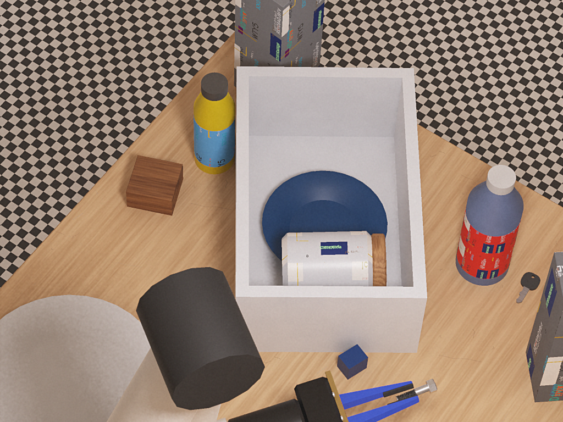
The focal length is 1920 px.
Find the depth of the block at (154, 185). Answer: about 2.18 m
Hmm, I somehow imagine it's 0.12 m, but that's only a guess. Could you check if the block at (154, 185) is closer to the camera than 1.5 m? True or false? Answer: false
